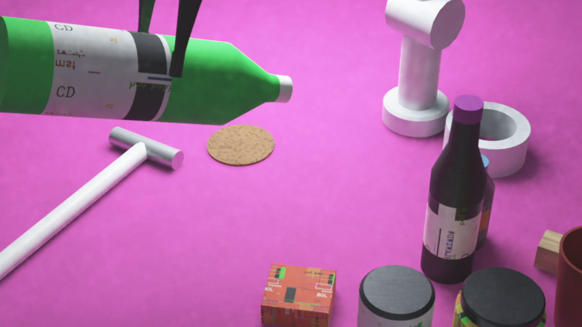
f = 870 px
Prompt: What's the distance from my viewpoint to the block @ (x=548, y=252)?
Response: 39.6 inches

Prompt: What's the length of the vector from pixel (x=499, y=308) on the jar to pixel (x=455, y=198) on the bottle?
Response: 5.5 inches

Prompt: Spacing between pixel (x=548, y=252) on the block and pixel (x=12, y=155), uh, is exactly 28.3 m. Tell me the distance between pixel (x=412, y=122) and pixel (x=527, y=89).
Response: 9.1 inches

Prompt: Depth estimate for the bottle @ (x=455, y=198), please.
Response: 36.6 inches

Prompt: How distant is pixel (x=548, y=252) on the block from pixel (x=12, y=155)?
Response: It looks closer to 28.3 inches, so I'd double-check that 28.3 m.

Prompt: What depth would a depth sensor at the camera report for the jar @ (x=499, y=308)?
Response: 33 inches

